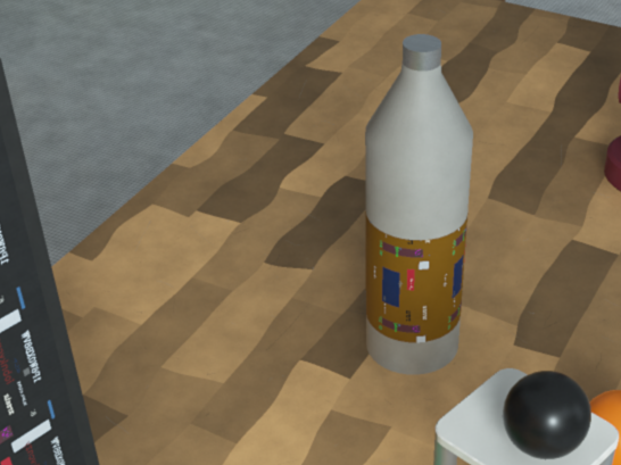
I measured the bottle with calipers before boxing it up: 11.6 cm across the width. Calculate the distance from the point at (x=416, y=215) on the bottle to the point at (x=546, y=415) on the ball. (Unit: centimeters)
I get 37.7 cm.
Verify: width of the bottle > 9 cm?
Yep.
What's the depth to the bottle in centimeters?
It's 121.9 cm away.
